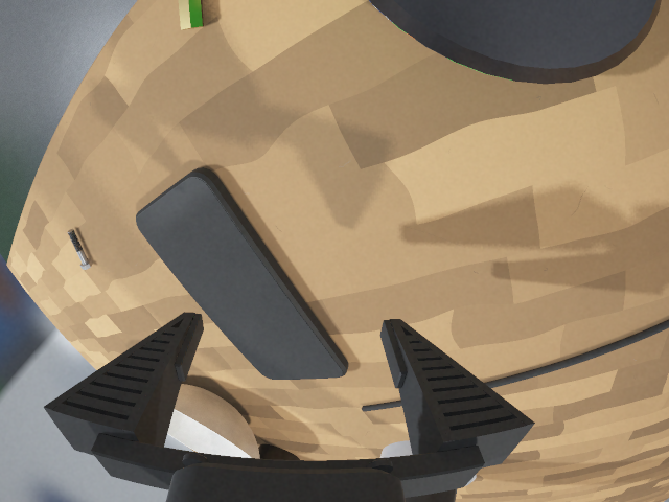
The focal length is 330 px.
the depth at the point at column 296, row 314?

16.4 centimeters

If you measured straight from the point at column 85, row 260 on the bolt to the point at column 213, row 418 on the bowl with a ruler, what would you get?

17 centimeters

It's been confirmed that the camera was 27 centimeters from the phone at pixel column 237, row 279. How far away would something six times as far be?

162 centimeters

